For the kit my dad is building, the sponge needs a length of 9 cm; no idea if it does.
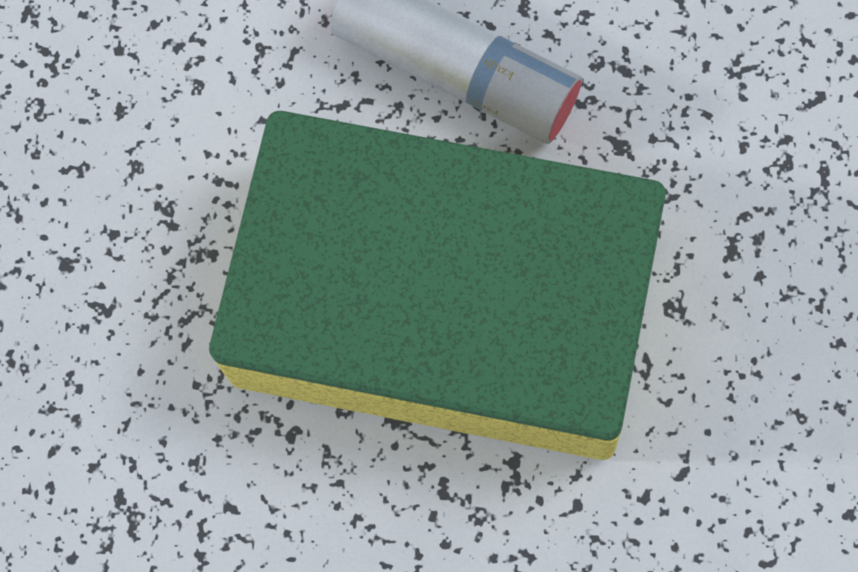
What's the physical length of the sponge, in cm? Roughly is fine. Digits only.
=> 11
